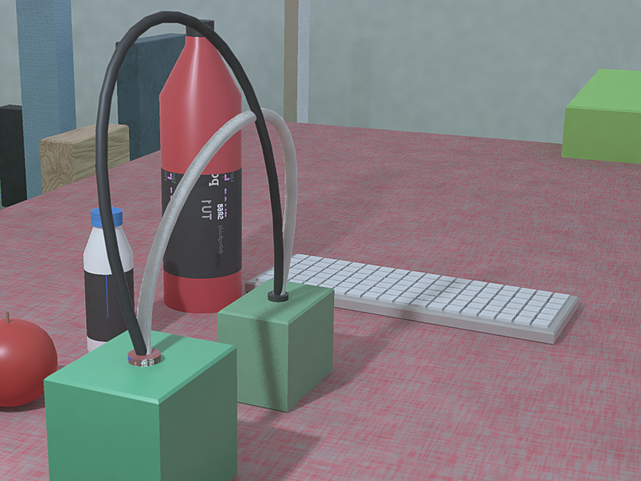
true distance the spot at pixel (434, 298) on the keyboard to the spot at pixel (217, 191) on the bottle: 268 millimeters.
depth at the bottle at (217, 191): 1123 millimeters.
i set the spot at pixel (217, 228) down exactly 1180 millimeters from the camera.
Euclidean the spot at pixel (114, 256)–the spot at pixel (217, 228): 424 millimeters.
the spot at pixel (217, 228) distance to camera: 1180 millimeters.
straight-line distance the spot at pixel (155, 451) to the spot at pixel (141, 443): 11 millimeters.
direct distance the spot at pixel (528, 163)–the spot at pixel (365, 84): 2534 millimeters.
